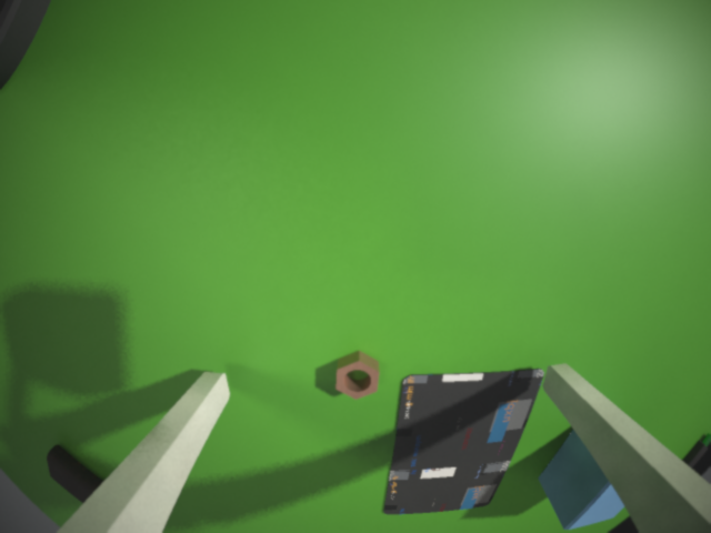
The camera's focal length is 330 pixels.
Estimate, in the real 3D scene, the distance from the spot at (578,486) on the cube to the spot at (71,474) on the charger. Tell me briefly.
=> Around 0.272 m.
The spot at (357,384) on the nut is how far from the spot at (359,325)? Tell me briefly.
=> My estimate is 0.02 m.
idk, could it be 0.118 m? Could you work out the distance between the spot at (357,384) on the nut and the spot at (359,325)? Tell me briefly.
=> Straight line: 0.02 m.
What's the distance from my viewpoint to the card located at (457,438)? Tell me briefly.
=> Its depth is about 0.11 m.
